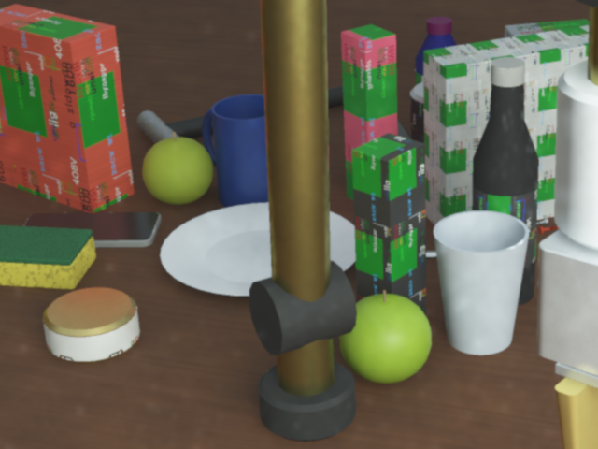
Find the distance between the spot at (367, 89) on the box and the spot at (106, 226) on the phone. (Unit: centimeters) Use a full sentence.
The vector from the spot at (367, 89) on the box to the spot at (106, 226) on the phone has a length of 31.6 centimetres.

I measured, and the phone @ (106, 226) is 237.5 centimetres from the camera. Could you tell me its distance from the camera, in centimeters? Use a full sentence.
Seen from the camera, the phone @ (106, 226) lies at a depth of 237.5 centimetres.

